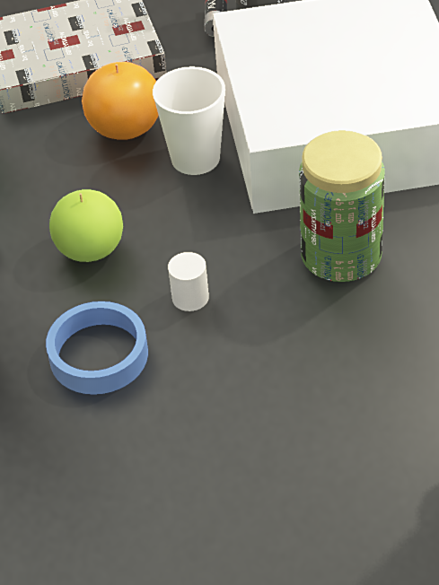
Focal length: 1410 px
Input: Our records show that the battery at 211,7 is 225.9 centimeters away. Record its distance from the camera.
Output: 225.9 centimeters
